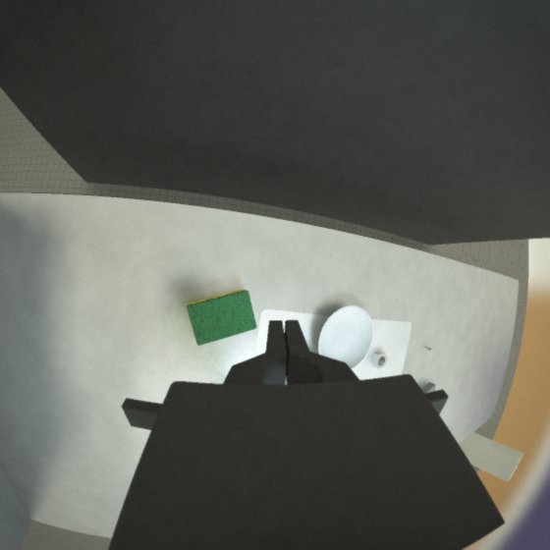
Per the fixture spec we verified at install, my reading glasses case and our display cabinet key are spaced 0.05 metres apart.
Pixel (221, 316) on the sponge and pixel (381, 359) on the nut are 0.36 metres apart.
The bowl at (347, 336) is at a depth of 0.46 metres.
